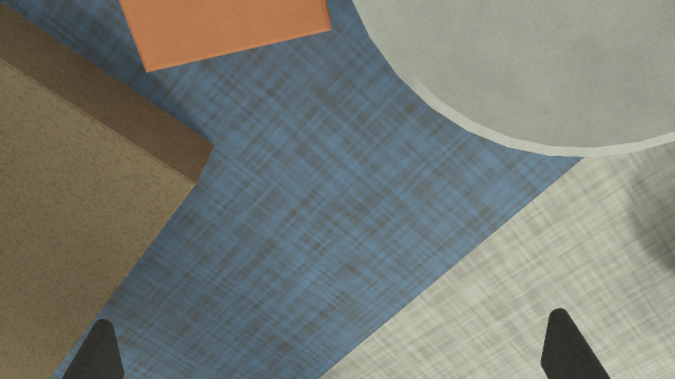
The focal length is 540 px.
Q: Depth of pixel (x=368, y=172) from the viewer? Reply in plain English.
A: 21.8 cm or so.
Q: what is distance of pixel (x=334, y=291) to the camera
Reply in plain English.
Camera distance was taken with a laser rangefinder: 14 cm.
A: It's 14 cm, as stated.
